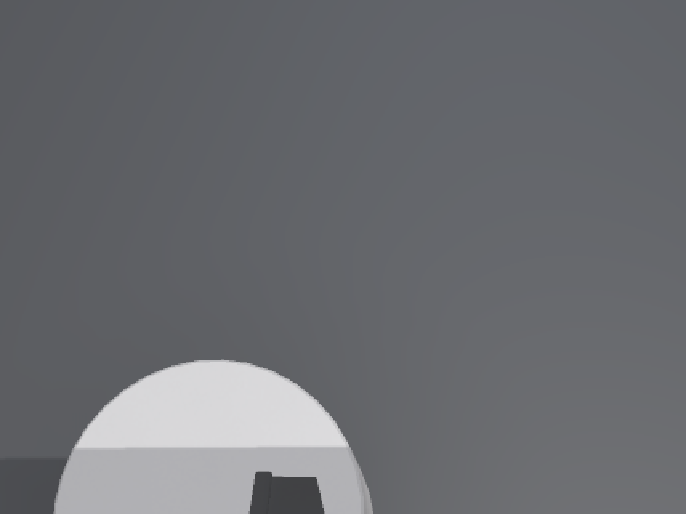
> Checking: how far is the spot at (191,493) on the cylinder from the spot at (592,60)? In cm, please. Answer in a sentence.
A string stretched from the spot at (191,493) on the cylinder to the spot at (592,60) would measure 13.5 centimeters.
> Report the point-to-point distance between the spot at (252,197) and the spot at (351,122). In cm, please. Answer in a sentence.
The spot at (252,197) and the spot at (351,122) are 2.9 centimeters apart.
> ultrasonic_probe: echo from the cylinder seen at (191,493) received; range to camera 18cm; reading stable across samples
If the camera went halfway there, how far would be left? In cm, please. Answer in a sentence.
It works out to 9 centimeters.
